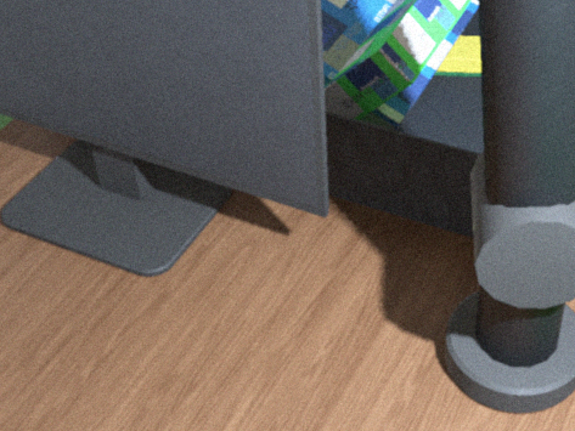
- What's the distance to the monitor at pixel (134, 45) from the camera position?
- The depth of the monitor at pixel (134, 45) is 103.2 cm.
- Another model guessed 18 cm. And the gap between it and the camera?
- The monitor at pixel (134, 45) has a depth from the camera of 103.2 cm.
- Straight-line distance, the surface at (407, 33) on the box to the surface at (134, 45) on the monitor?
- Going straight from the surface at (407, 33) on the box to the surface at (134, 45) on the monitor covers 30.7 cm.
